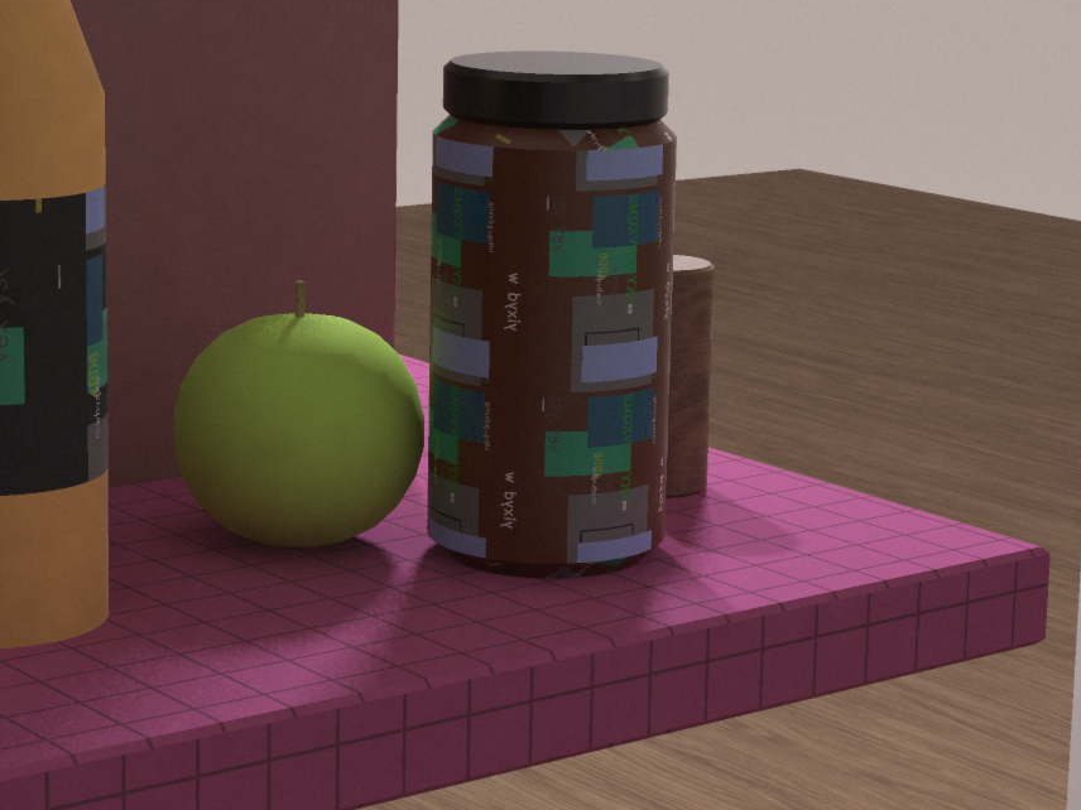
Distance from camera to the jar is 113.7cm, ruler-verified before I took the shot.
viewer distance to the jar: 113.7cm
